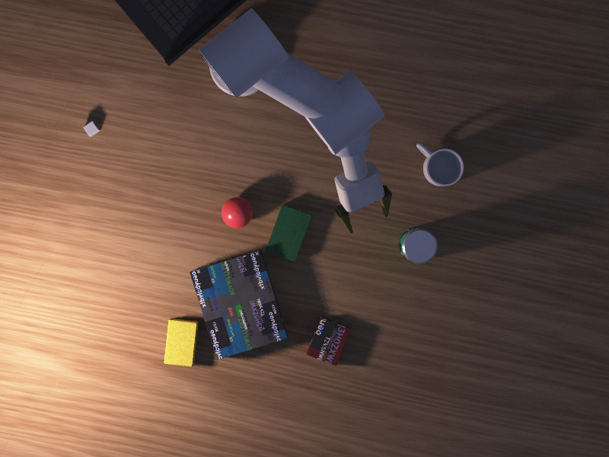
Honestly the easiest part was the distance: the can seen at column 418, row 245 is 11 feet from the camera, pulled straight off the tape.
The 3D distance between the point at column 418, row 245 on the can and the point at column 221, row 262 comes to 2 feet.
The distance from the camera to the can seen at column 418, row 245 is 11 feet.
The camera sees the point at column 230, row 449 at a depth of 12 feet.
